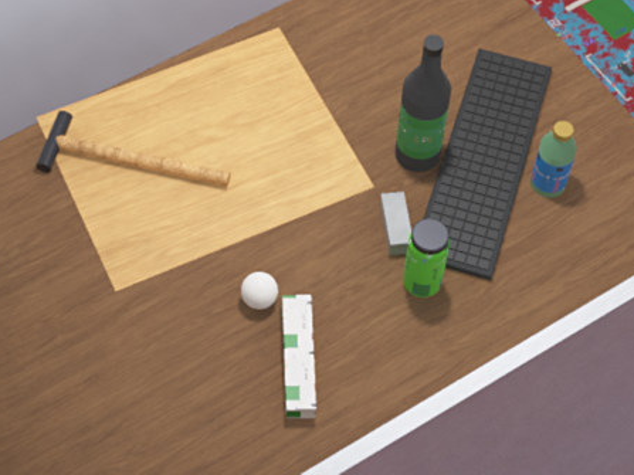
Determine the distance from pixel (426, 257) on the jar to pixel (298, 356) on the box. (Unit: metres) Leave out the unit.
0.24

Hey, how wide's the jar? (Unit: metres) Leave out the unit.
0.06

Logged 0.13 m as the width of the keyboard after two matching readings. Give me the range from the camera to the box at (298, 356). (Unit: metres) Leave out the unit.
2.18

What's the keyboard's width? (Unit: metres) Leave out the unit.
0.13

